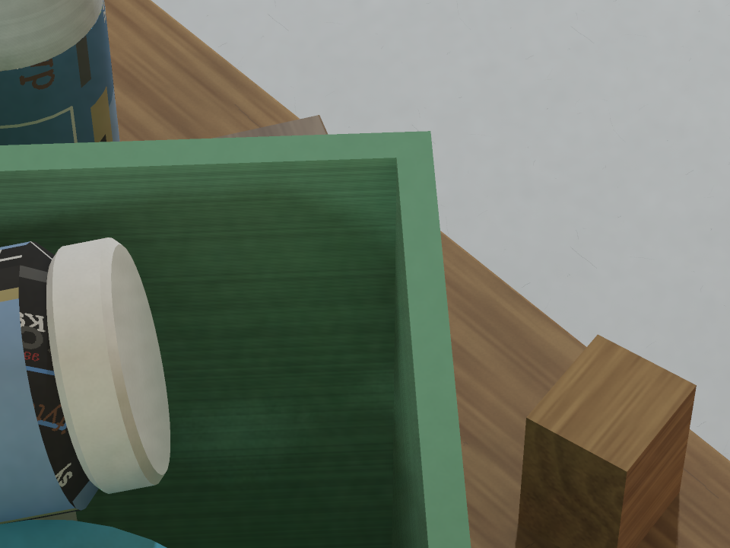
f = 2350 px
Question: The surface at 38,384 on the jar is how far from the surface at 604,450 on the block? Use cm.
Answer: They're about 20.7 centimetres apart.

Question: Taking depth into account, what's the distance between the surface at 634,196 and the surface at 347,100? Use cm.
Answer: I get 27 centimetres.

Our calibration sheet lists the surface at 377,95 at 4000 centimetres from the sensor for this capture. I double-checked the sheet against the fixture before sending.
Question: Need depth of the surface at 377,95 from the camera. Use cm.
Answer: It looks closer to 205.7 centimetres, so I'd double-check that 4000 centimetres.

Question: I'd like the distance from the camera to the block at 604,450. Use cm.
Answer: Depth: 66.9 centimetres.

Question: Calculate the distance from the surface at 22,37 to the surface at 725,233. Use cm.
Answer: It's about 133 centimetres.

